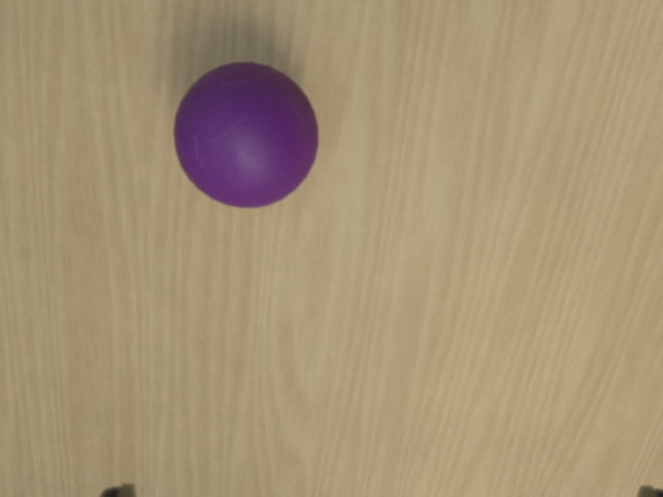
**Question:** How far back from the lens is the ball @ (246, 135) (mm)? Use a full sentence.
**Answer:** The z-distance from the camera to the ball @ (246, 135) is 166 millimeters.

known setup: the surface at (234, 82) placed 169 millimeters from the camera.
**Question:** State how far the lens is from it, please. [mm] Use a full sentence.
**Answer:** Relative to the camera, the surface at (234, 82) sits at a depth of 169 millimeters.

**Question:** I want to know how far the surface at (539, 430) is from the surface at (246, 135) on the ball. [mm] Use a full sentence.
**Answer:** Taking depth into account, the surface at (246, 135) on the ball and the surface at (539, 430) are 187 millimeters apart.

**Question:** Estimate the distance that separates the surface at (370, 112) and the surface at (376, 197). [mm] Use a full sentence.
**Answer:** The direct distance between the surface at (370, 112) and the surface at (376, 197) works out to 30 millimeters.

